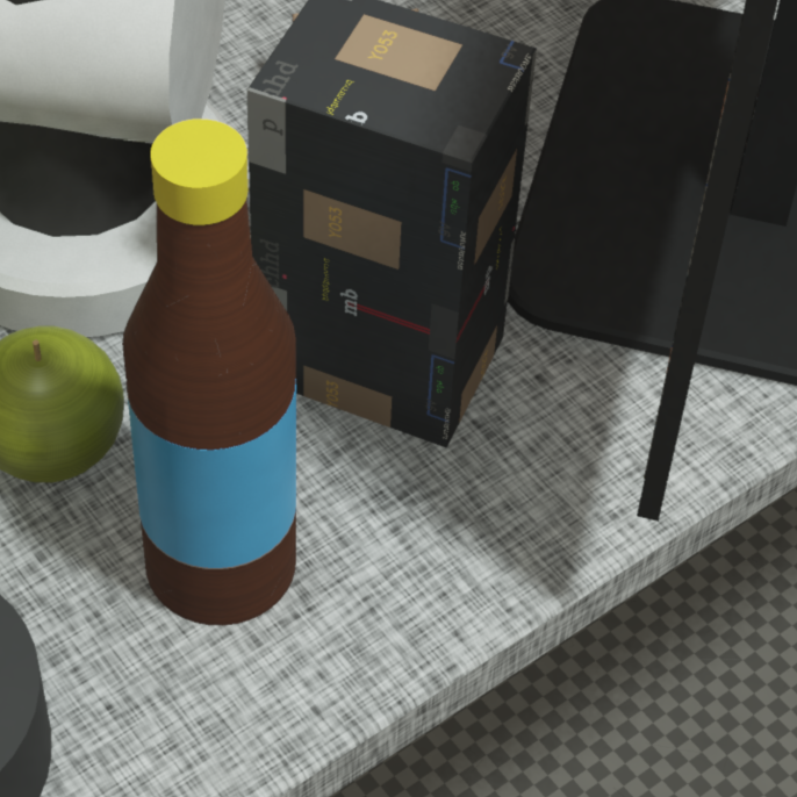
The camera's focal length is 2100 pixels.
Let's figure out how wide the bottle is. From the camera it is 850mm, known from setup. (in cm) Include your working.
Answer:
Depth = 85.0 cm, as given
Edges: (125, 374), (295, 369)
Apparent size = sqrt((295 - 125)**2 + (374 - 369)**2) = 170 px
True size = depth * apparent size / focal length = 85.0 * 170 / 2100 = 6.9 cm
